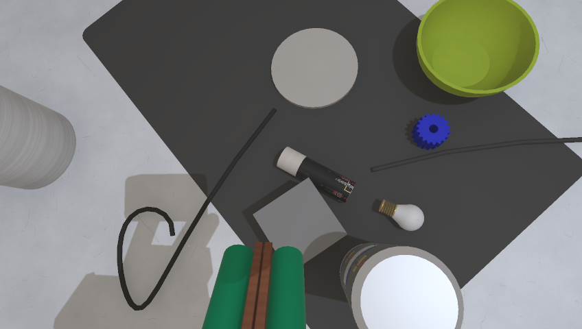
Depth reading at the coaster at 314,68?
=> roughly 0.332 m
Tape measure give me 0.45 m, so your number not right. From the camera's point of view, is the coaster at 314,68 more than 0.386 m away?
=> yes
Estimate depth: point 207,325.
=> roughly 0.094 m
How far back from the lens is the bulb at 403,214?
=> roughly 0.377 m
